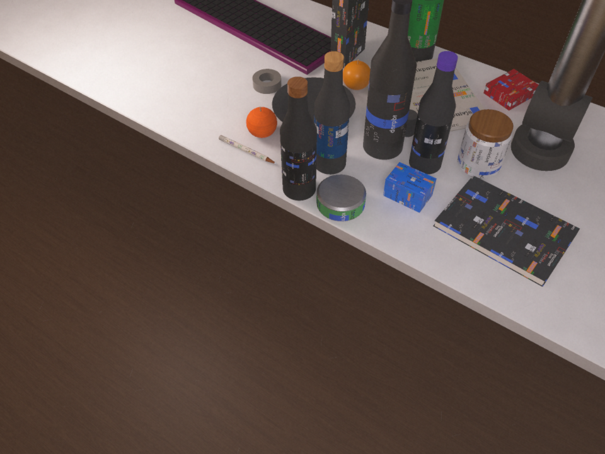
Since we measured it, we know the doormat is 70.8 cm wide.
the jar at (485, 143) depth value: 99.7 cm.
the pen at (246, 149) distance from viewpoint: 110.3 cm.
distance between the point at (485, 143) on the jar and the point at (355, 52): 42.1 cm.
